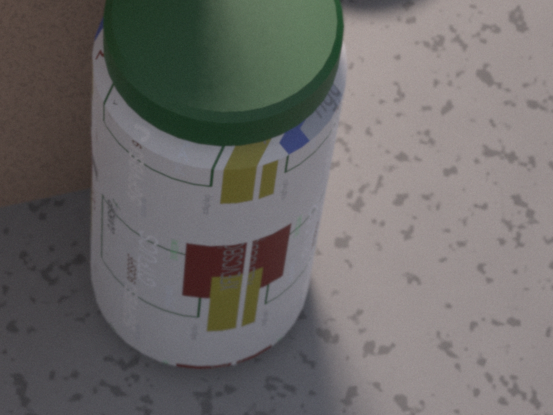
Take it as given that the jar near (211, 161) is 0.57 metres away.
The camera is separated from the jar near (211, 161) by 0.57 metres.
